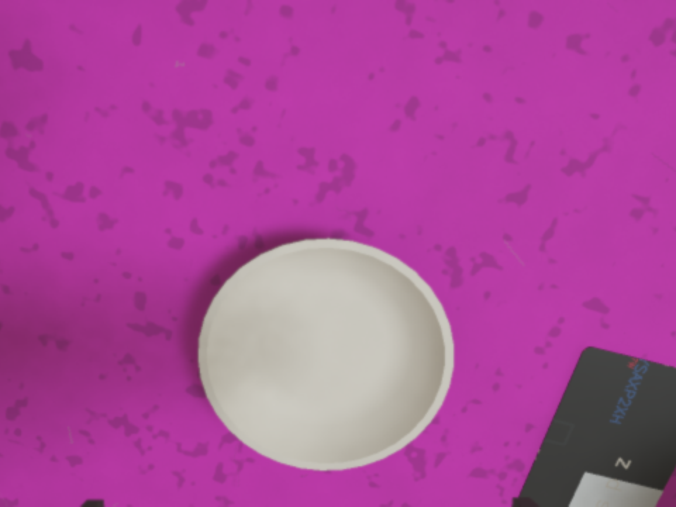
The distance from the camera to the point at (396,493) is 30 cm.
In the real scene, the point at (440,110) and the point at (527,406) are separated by 15.2 cm, point to point.
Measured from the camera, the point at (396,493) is 30 cm away.
